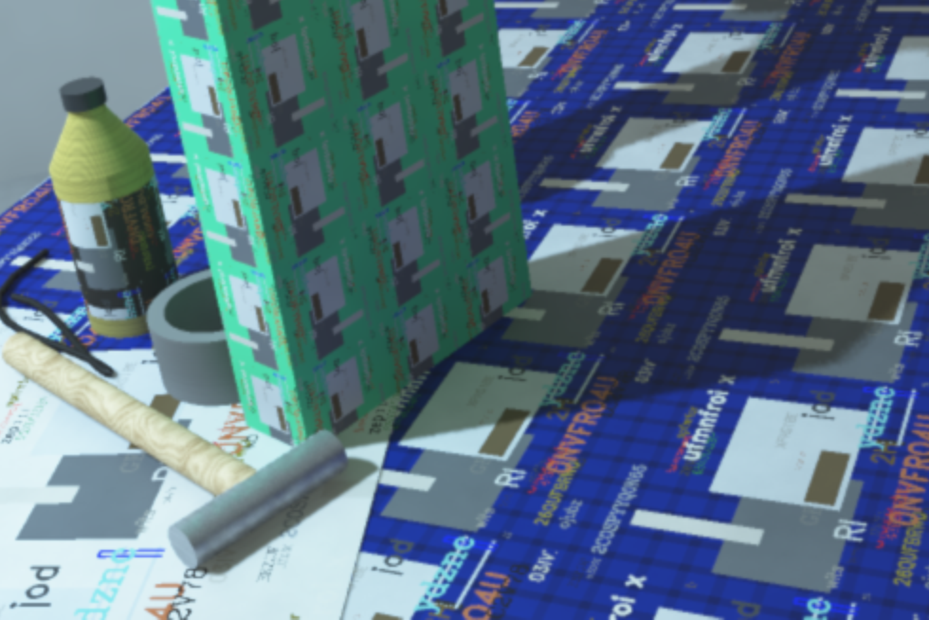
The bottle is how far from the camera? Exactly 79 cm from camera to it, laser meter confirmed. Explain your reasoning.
Distance ≈ 79.0 cm (given)
No estimate is needed, so the answer is 79.0 cm.
